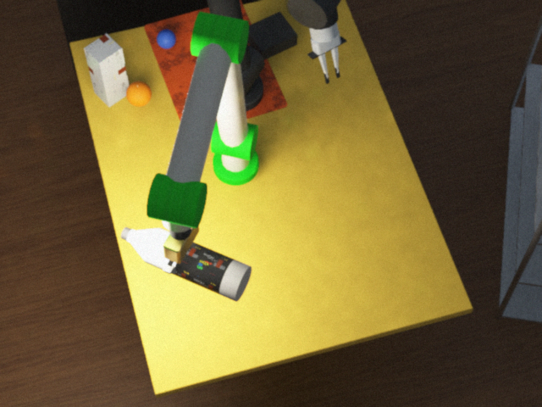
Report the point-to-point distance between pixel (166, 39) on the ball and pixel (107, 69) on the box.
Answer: 0.27 metres
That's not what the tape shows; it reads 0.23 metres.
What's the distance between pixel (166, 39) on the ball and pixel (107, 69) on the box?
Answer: 0.23 metres
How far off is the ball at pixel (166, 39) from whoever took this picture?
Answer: 2.68 metres
